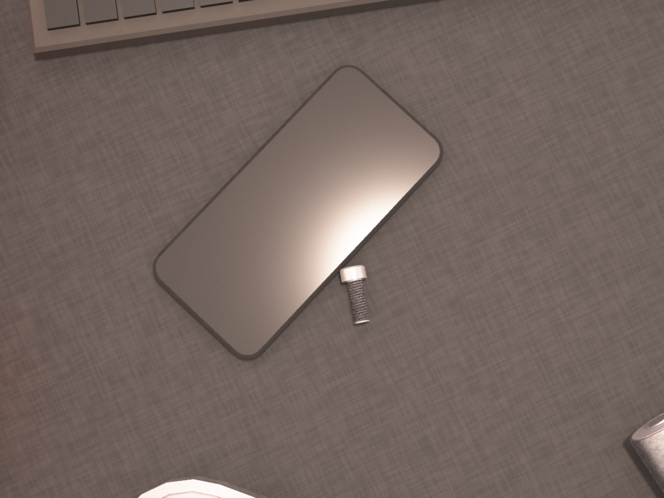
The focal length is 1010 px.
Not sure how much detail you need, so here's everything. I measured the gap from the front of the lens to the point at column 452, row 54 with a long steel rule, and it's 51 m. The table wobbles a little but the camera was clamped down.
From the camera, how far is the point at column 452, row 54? I think there's been a mix-up: it looks like 51 centimetres, not 51 m.
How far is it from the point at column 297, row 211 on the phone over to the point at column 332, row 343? Roughly 6.7 centimetres.
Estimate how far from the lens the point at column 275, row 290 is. Roughly 48.8 centimetres.
